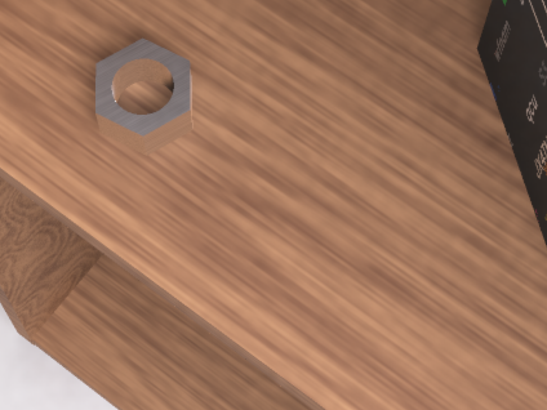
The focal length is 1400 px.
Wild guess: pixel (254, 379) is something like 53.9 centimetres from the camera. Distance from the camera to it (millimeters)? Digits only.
630

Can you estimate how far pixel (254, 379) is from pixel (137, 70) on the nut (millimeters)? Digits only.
271

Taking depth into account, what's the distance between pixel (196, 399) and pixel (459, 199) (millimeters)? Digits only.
274

